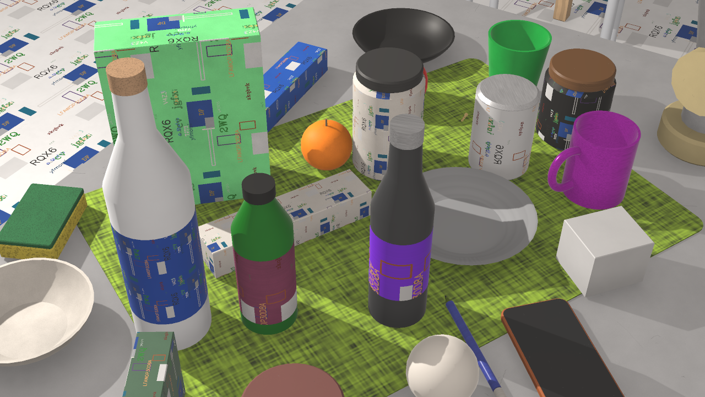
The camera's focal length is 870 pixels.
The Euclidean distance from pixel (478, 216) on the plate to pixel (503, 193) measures 4 centimetres.
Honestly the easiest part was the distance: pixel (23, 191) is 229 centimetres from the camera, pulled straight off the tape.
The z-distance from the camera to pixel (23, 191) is 229 centimetres.
